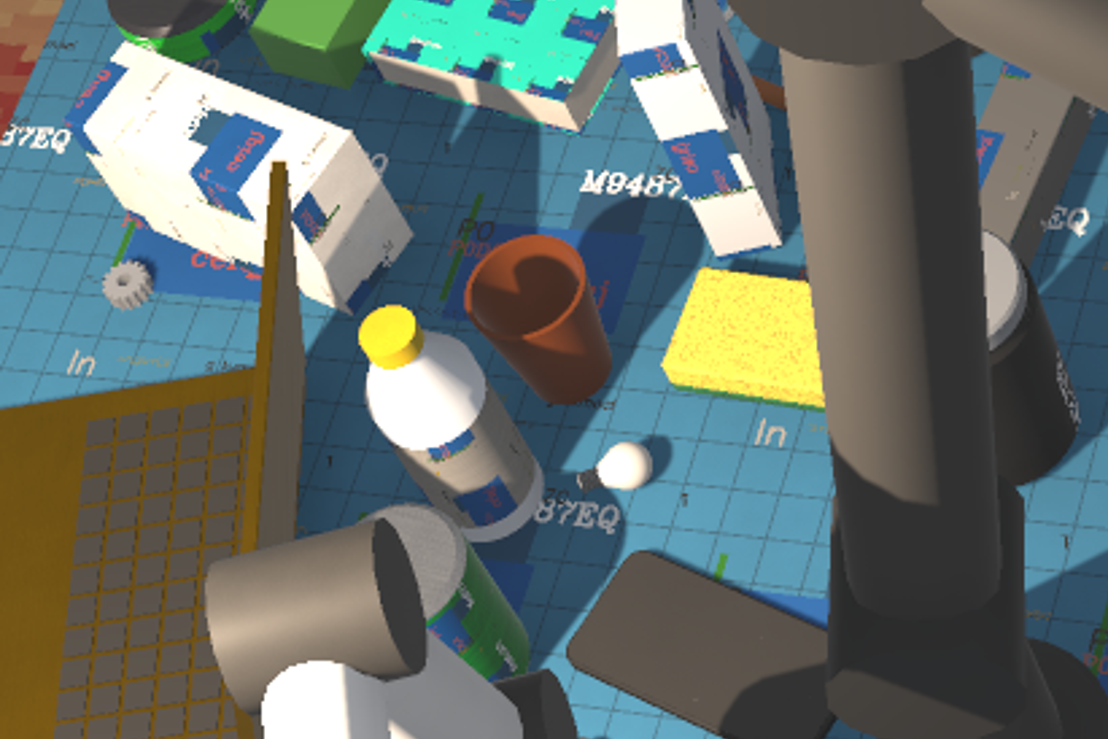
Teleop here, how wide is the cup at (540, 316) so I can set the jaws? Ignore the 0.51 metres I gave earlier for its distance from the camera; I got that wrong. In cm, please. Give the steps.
Depth: about 203.7 cm
Edge pixels: (490, 251), (605, 376)
Size in pixels = sqrt((605 - 490)^2 + (376 - 251)^2) = 170 px
Focal length: about 3820 px
Real size = depth * size in pixels / focal length = 203.7 * 170 / 3820 = 9.1 cm
